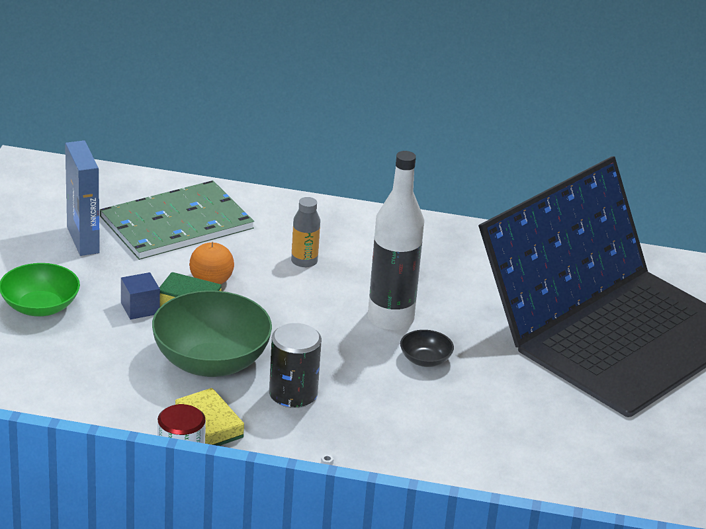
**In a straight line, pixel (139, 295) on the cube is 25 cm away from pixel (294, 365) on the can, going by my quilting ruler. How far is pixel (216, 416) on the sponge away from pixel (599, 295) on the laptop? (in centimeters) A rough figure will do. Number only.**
54

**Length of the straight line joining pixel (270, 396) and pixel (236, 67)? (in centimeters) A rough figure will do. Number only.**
182

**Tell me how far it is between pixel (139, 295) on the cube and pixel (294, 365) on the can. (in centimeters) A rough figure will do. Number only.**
25

